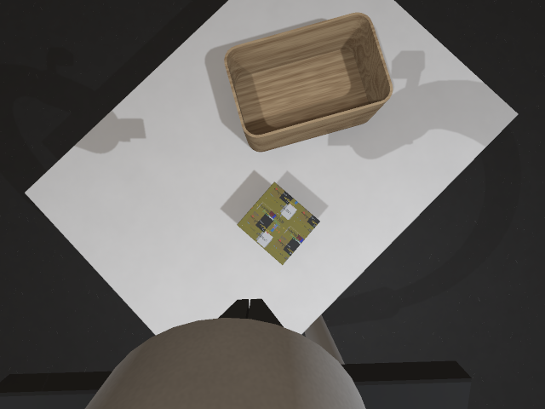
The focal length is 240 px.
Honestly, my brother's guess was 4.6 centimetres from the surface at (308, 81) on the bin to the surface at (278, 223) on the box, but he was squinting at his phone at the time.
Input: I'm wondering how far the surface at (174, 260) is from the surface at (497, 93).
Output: 150.9 centimetres
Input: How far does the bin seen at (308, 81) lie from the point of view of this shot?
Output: 45.4 centimetres
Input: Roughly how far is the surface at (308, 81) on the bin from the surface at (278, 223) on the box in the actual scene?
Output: 27.5 centimetres
